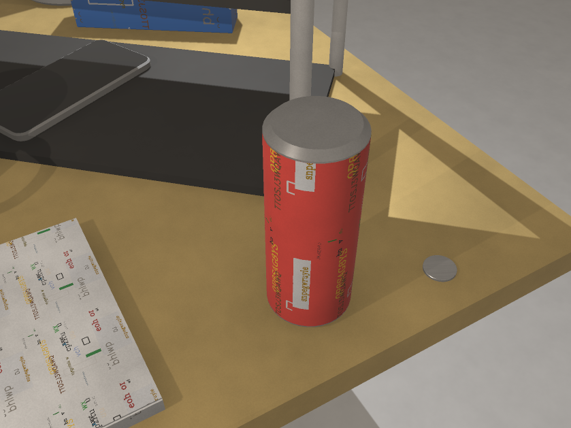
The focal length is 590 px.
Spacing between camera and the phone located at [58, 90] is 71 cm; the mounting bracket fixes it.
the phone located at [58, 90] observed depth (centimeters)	71
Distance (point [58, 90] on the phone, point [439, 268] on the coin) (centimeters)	48.8
